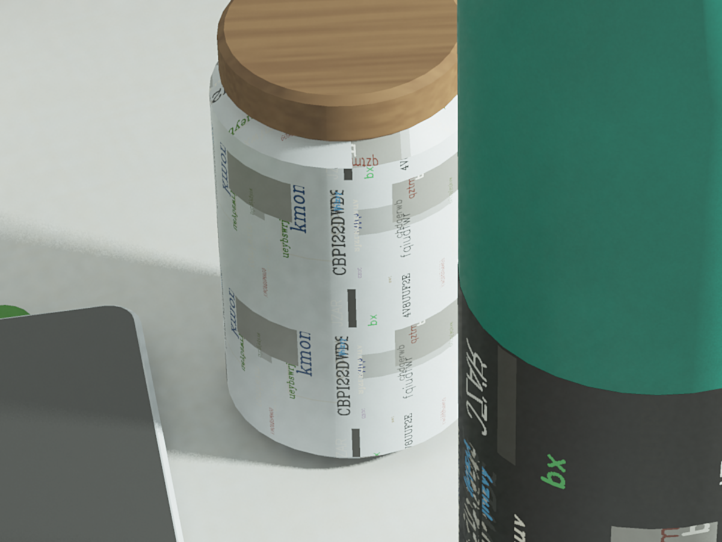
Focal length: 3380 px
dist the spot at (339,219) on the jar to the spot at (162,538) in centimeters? Looks like 10.1 centimetres.
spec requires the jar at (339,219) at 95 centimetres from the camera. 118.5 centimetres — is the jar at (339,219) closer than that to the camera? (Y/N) Y.
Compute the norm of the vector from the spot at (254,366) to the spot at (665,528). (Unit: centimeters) Close to 20.1 centimetres.
